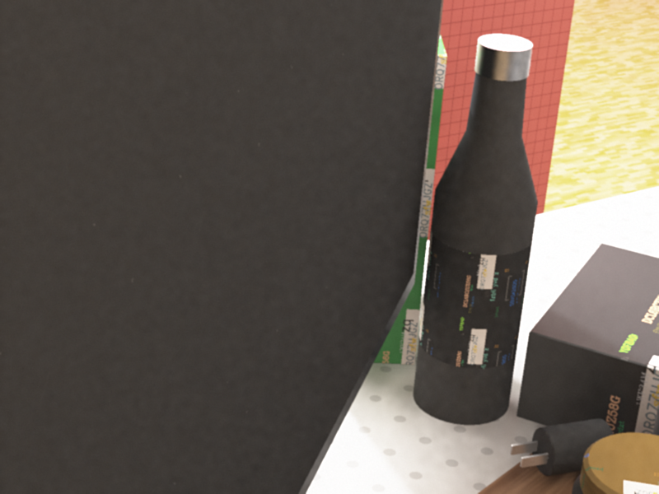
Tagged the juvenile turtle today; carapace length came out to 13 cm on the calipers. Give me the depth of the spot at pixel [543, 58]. 142 cm
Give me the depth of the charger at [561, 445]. 78 cm
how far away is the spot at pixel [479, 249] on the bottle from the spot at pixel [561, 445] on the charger 12 cm
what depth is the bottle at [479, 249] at 78.4 cm
